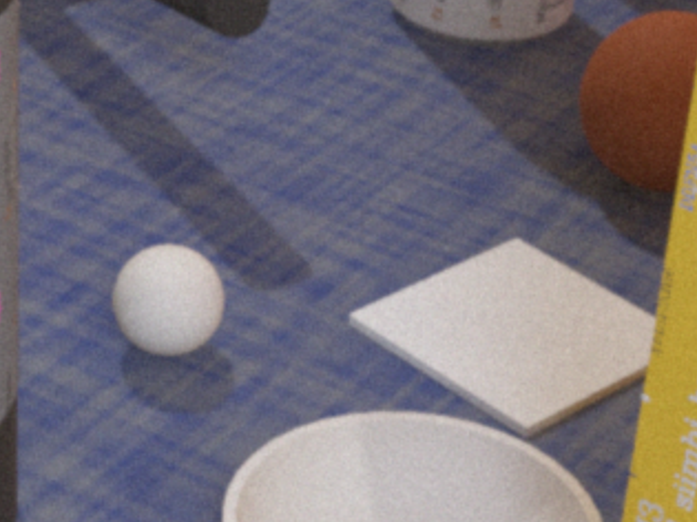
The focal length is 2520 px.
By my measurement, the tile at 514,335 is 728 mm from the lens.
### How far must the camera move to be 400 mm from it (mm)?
328 mm

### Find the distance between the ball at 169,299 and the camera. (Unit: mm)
~692 mm

